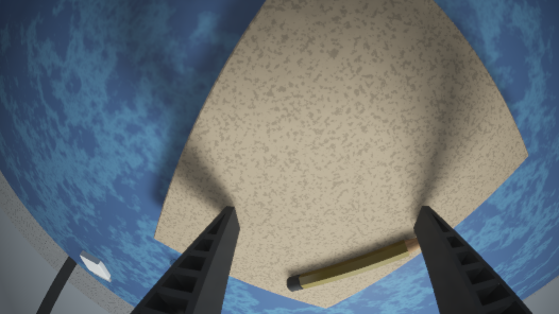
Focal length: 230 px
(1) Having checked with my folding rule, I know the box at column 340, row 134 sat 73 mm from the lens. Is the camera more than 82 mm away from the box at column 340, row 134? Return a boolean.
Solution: False
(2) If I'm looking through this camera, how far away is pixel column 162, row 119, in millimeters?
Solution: Around 99 mm.
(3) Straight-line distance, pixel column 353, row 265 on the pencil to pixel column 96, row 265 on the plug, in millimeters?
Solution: Around 260 mm.
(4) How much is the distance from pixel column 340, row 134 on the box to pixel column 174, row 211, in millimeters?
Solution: Around 80 mm.
